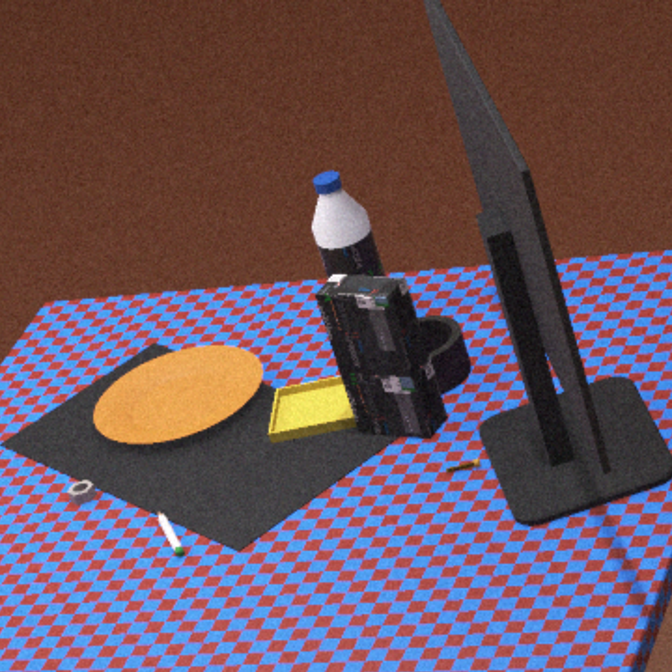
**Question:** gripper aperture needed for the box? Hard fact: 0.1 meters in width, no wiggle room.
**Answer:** 0.1 meters

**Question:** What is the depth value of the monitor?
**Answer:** 2.93 meters

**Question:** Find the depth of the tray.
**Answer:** 3.28 meters

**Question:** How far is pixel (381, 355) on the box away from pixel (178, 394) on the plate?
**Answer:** 0.35 meters

